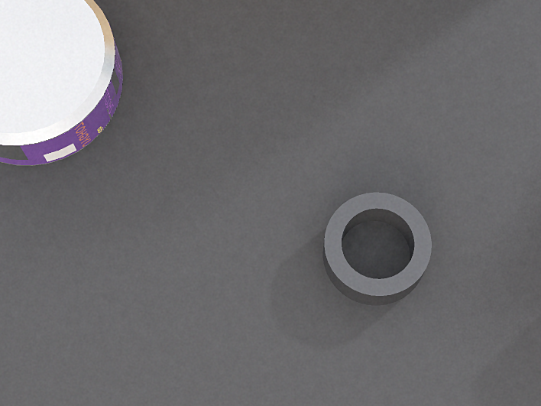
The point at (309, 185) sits 20.6 inches from the camera.
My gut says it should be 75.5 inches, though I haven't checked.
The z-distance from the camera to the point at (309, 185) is 20.6 inches.
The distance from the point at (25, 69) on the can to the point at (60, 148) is 1.5 inches.
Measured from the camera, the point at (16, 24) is 20.1 inches away.
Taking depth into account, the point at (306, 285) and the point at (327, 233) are 1.1 inches apart.
